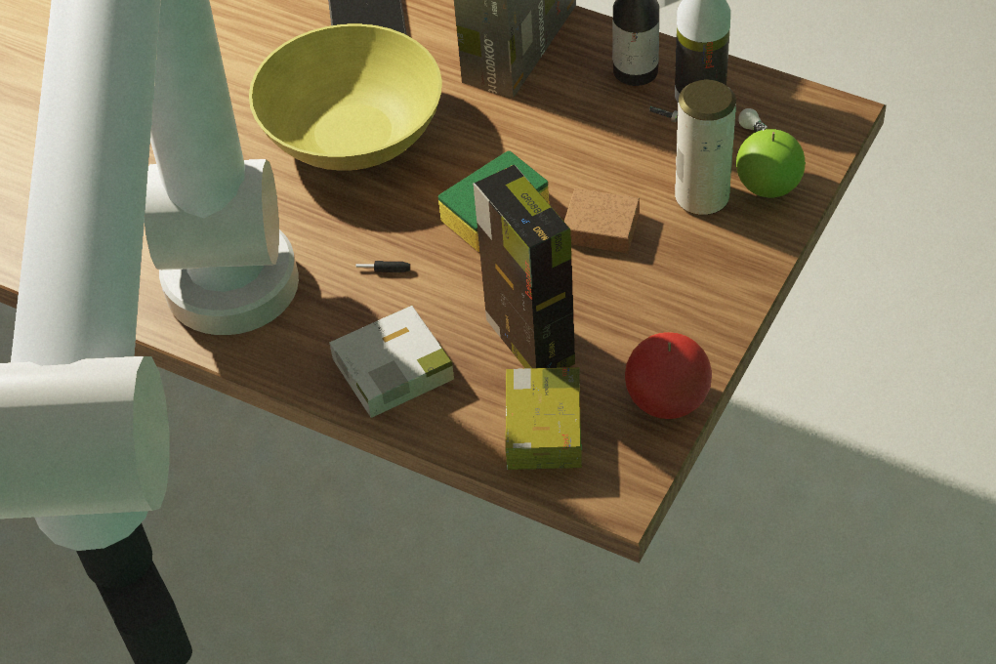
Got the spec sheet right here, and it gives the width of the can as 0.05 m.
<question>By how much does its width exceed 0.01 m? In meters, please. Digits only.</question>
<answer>0.04</answer>
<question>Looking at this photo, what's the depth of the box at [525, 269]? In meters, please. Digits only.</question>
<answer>1.43</answer>
